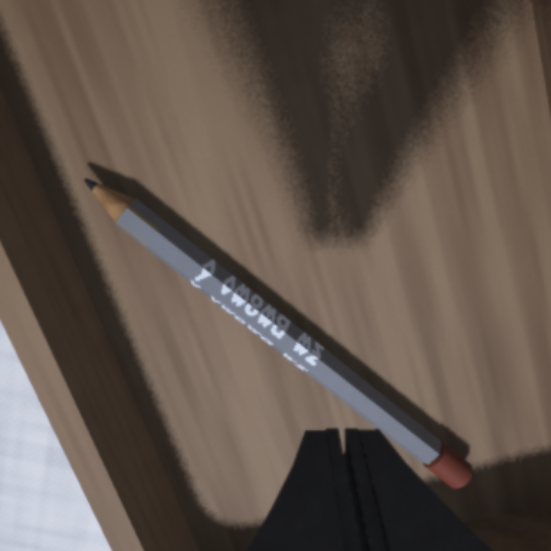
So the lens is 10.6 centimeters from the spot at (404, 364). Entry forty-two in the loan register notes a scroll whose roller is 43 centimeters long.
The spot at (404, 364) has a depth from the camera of 10.6 centimeters.
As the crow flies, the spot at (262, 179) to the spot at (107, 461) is 4.8 centimeters.
